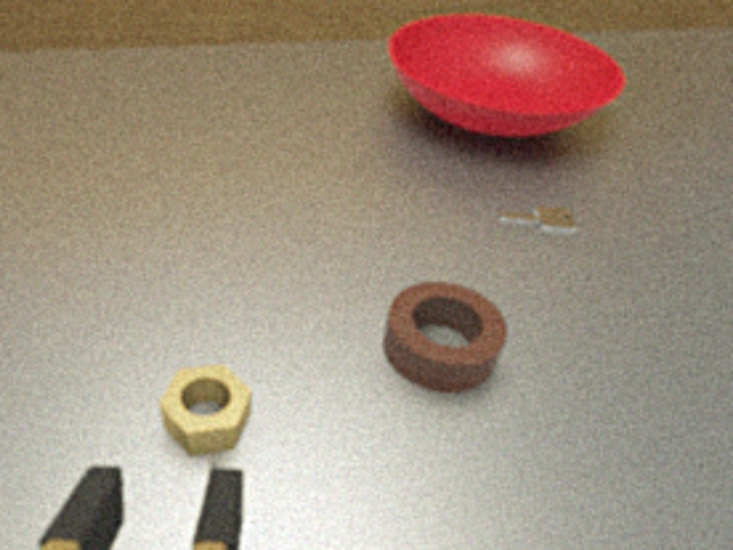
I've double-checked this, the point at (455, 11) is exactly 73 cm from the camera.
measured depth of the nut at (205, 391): 25.2 cm
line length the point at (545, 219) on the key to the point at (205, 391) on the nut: 23.2 cm
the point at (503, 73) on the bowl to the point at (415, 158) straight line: 14.7 cm
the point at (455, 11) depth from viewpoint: 73 cm
